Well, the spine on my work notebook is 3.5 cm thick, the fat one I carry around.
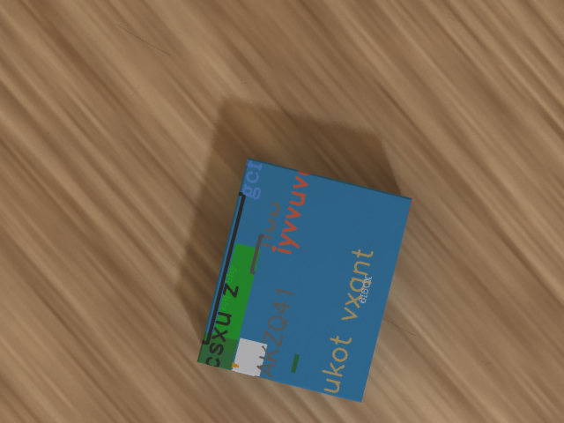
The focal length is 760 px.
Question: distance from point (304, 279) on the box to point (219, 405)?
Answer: 7.4 cm

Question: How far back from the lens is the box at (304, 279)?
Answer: 31 cm

